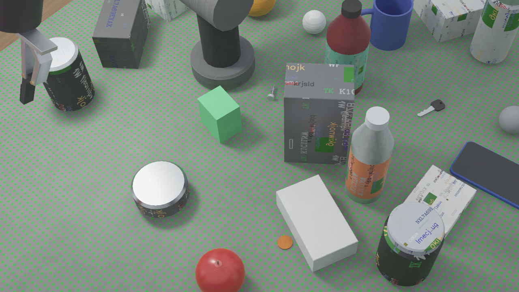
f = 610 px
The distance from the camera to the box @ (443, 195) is 89 cm.
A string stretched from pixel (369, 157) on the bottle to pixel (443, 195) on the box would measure 15 cm.
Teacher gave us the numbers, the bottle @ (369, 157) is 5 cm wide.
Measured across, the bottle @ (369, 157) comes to 5 cm.
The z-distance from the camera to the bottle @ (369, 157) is 74 cm.
